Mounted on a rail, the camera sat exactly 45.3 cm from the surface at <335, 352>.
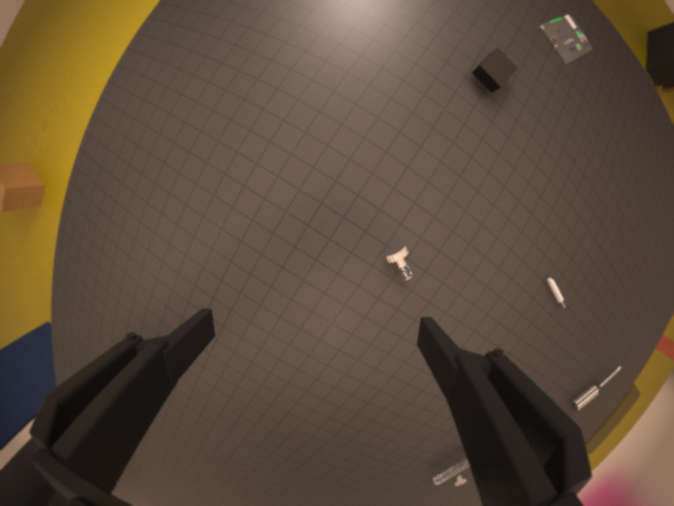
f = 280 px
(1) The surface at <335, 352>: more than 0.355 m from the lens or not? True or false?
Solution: true
